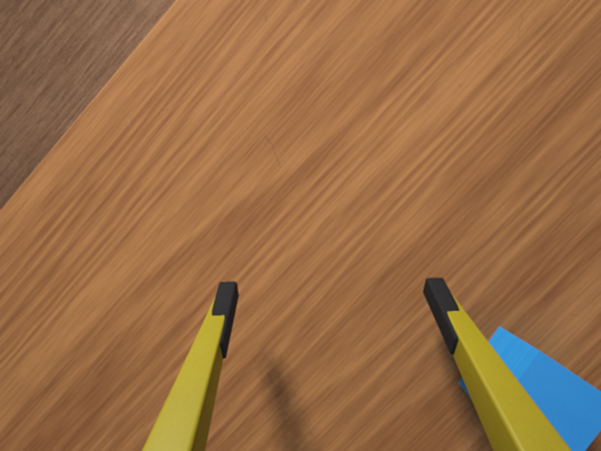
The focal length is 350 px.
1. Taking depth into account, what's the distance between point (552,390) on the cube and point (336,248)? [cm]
approximately 8.1 centimeters
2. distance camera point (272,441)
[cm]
approximately 14 centimeters
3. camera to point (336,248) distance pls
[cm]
approximately 13.8 centimeters
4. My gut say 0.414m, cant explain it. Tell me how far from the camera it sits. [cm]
approximately 13.8 centimeters
